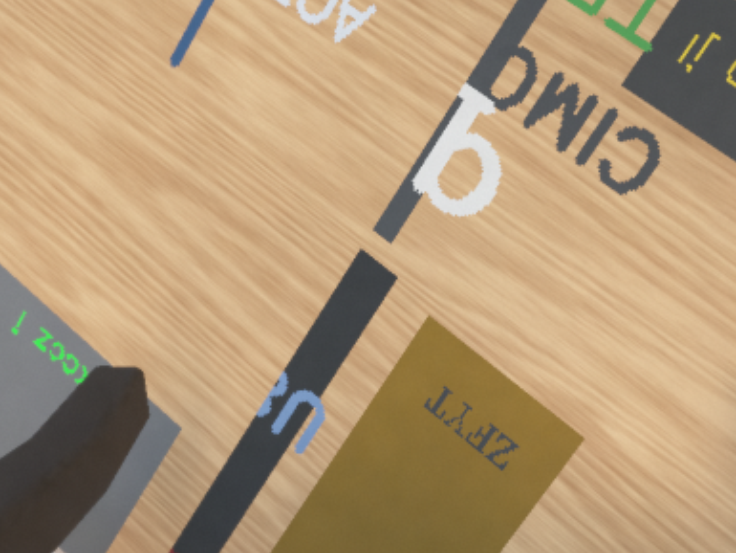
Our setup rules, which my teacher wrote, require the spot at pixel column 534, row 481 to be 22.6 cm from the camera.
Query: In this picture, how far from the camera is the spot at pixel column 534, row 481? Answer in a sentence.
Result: The spot at pixel column 534, row 481 sits 19.4 cm from the camera.
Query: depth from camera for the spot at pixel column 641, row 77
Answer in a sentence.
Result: Along the camera's viewing axis, the spot at pixel column 641, row 77 is 18 cm out.
